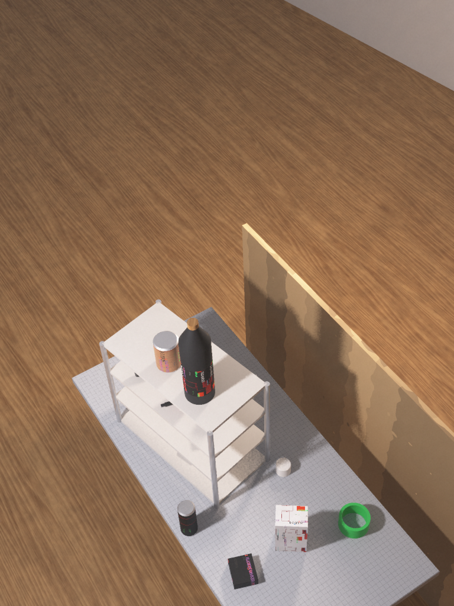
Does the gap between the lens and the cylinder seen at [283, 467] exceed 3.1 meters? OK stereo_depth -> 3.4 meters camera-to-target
Yes.
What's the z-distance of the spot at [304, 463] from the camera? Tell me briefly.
It's 3.5 meters away.
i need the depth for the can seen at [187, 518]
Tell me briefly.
Depth: 3.2 meters.
